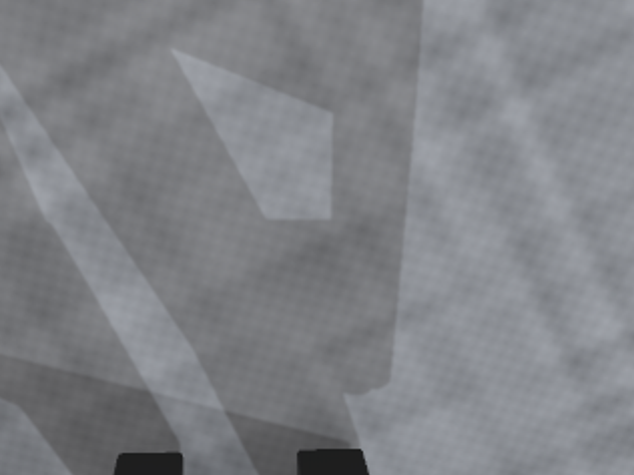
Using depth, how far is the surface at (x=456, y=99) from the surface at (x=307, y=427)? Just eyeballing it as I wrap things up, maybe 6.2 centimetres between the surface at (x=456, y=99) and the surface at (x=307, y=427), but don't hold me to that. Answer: Roughly 4.9 centimetres.
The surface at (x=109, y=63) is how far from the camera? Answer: Roughly 12.1 centimetres.
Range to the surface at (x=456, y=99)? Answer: Roughly 12.6 centimetres.
